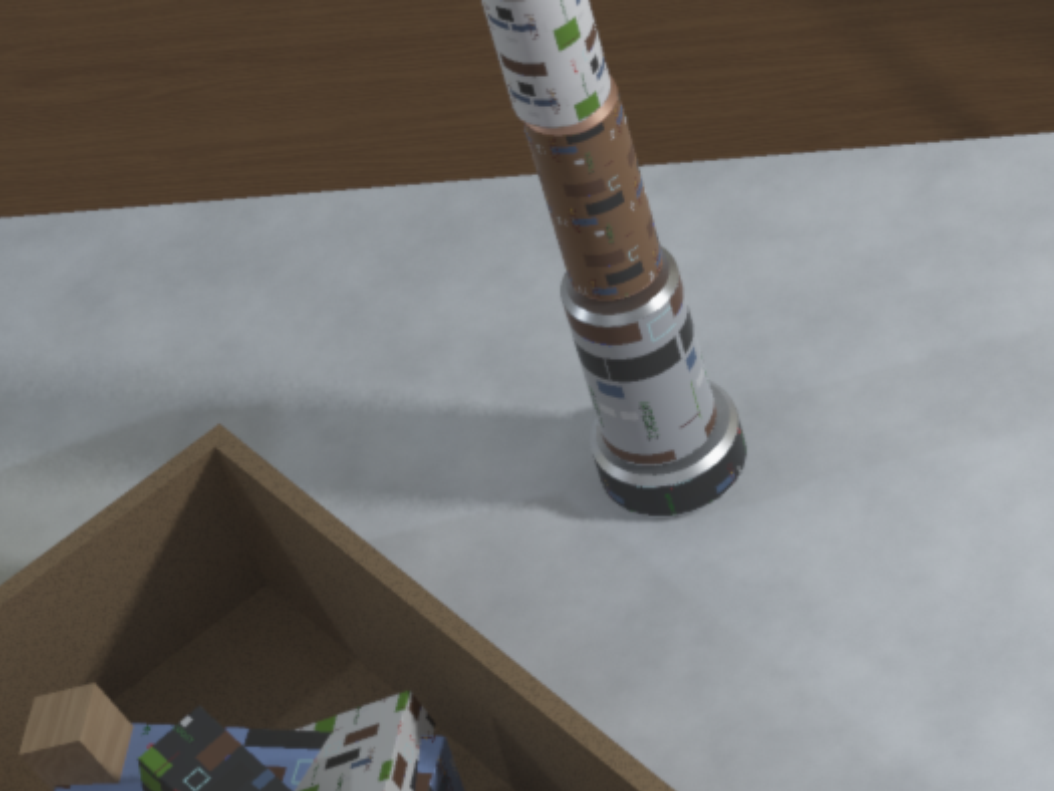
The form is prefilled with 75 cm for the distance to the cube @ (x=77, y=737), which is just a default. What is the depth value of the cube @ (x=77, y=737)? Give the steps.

Actual size ~ 6.0 cm
Endpoints: (23, 743), (131, 730)
Size in the image = sqrt((131 - 23)**2 + (743 - 730)**2) = 109 px
Focal length ~ 5200 px
Distance from the camera = focal length * actual size / size in the image = 5200 * 6.0 / 109 = 286.2 cm
